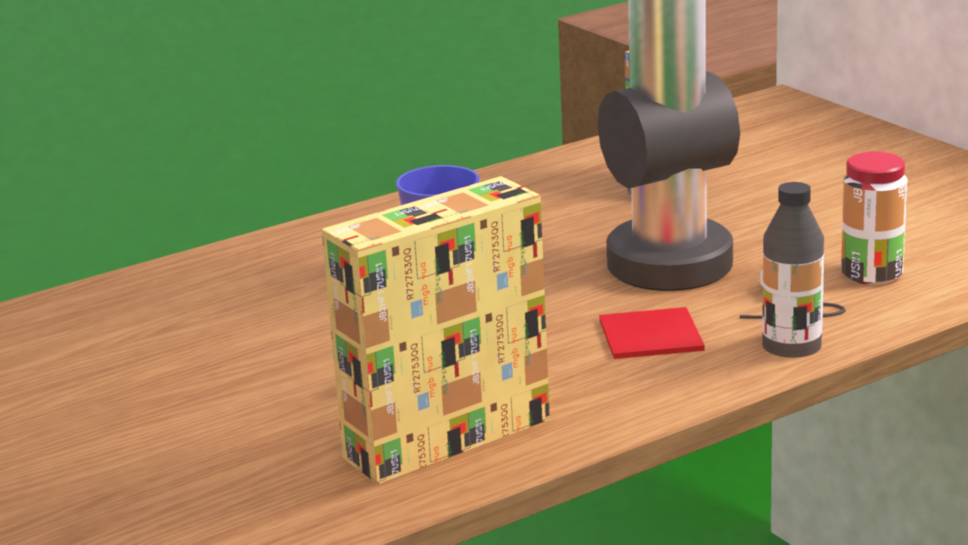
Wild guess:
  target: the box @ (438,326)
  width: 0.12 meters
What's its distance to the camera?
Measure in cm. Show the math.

Real size ≈ 19.3 cm
Edge pixels: (332, 340), (545, 320)
Size in pixels = sqrt((545 - 332)^2 + (340 - 320)^2) = 214 px
Focal length ≈ 1890 px
Distance = focal length * real size / size in pixels = 1890 * 19.3 / 214 = 170.5 cm
